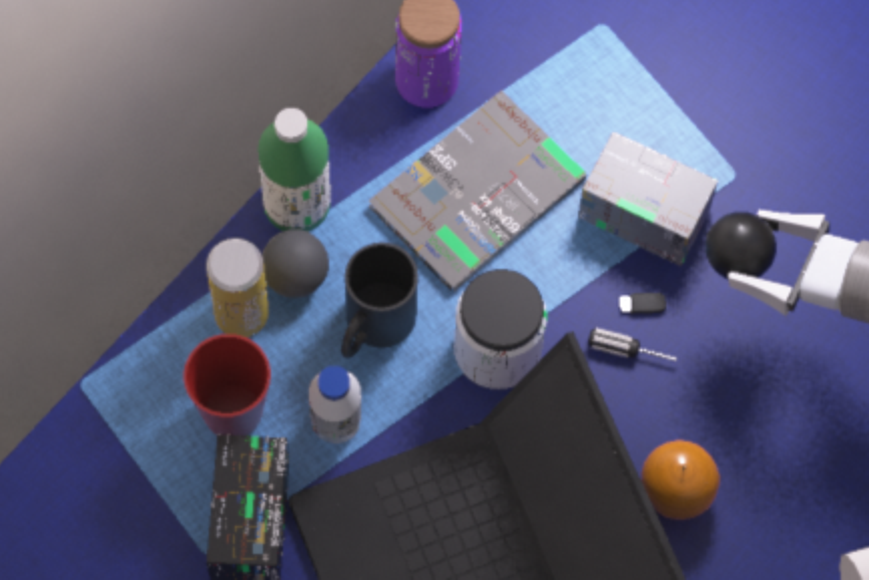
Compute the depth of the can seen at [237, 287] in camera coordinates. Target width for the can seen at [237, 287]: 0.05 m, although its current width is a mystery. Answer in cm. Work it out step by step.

True size ≈ 4.9 cm
Edge pixels: (211, 291), (263, 285)
Apparent size = √((263 − 211)² + (291 − 285)²) = 52 px
Focal length ≈ 2720 px
Depth = focal length × true size ÷ apparent size = 2720 × 4.9 ÷ 52 = 256.3 cm
